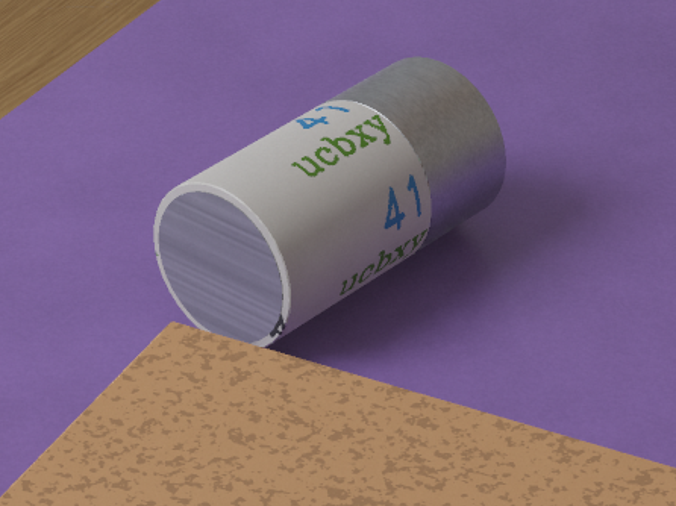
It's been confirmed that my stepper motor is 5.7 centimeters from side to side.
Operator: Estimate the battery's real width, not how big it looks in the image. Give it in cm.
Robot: 2.5
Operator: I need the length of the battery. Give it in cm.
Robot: 5.5
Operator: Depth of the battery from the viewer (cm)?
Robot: 43.5
